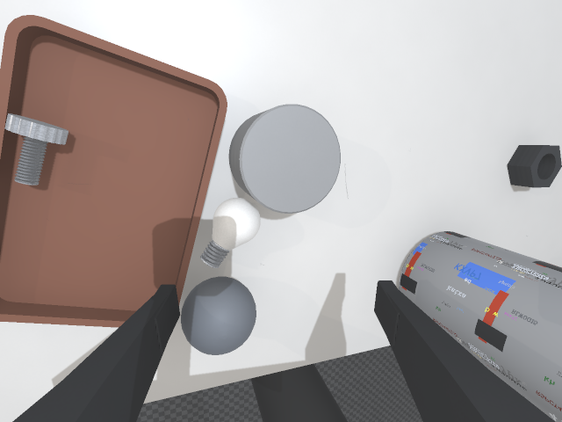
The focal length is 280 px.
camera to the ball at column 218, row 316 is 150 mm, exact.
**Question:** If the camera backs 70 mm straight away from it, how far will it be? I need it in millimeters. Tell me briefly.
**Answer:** It works out to 220 mm.

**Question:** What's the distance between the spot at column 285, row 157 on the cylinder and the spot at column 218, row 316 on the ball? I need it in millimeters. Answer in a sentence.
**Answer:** A string stretched from the spot at column 285, row 157 on the cylinder to the spot at column 218, row 316 on the ball would measure 91 mm.

